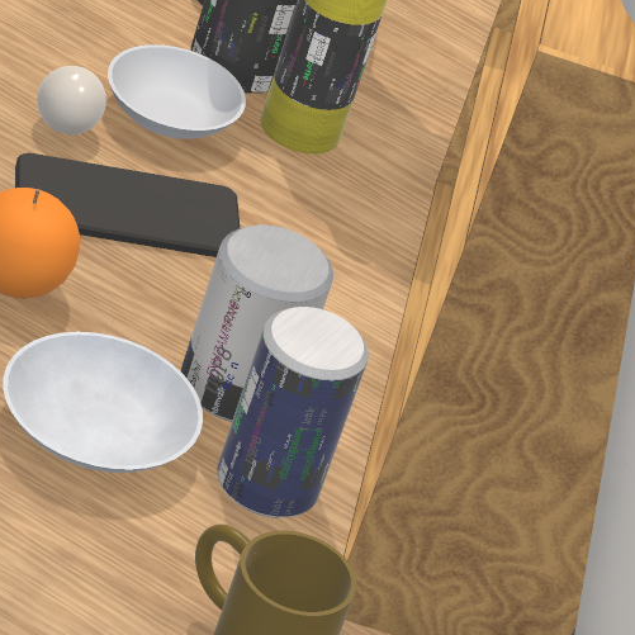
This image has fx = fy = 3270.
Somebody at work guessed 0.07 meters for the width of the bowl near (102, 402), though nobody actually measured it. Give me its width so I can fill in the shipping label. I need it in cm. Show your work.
Distance ~ 203.3 cm
Opposite edges: (5, 370), (198, 434)
Apparent span = sqrt((198 - 5)**2 + (434 - 370)**2) = 203 px
Physical span = distance * apparent span / focal length = 203.3 * 203 / 3270 = 12.6 cm
